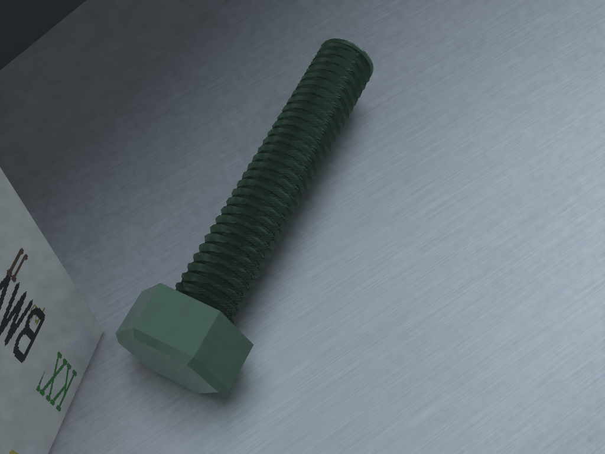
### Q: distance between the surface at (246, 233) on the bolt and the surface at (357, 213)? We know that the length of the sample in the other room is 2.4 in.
1.8 in

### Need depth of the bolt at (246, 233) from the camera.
9.1 in

